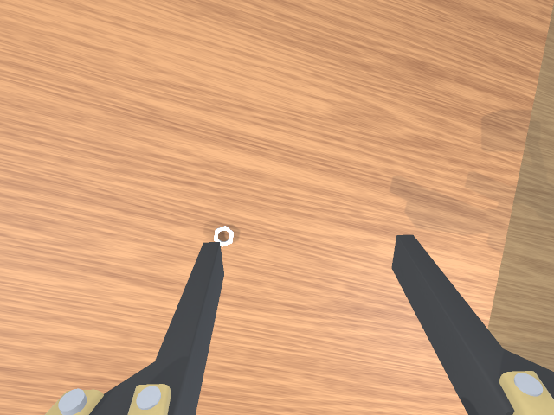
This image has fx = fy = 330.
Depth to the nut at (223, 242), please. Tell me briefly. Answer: The distance between the lens and the nut at (223, 242) is 34.7 cm.
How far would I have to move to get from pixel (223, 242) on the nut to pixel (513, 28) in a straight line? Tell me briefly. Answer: The distance from pixel (223, 242) on the nut to pixel (513, 28) is 44.6 cm.
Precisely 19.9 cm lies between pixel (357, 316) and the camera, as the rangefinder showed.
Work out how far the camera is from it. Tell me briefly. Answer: Pixel (357, 316) has a depth from the camera of 19.9 cm.
